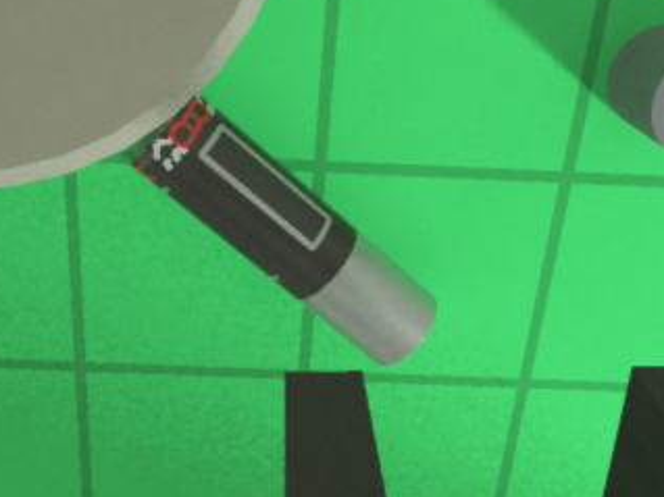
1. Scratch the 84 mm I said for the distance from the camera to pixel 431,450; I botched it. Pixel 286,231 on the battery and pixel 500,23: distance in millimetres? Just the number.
56
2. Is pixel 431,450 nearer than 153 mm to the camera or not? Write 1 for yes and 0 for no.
0
